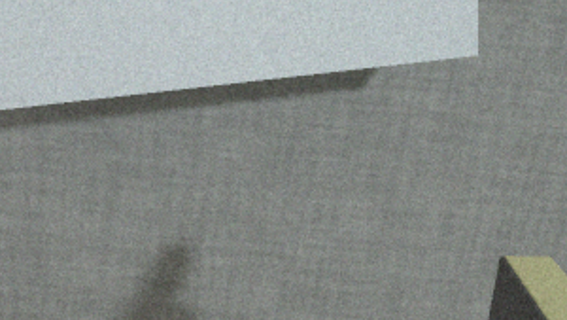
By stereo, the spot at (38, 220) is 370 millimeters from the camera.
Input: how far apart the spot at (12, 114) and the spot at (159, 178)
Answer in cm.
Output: 6.9 cm
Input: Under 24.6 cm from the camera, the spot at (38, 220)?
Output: nope
